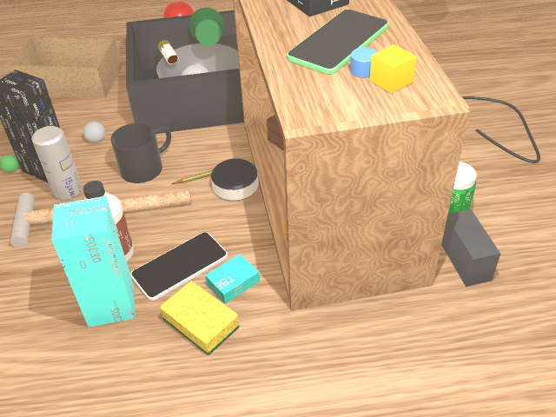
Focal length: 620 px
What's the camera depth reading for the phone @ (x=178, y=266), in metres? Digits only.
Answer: 1.009
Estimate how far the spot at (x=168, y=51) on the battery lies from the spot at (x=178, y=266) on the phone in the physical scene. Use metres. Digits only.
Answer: 0.536
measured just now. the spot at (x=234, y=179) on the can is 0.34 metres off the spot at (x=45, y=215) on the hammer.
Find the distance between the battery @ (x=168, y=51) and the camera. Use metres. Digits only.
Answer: 1.347
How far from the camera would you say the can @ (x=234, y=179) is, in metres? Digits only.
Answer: 1.133
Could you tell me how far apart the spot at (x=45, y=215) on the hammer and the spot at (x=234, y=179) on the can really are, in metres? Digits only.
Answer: 0.34
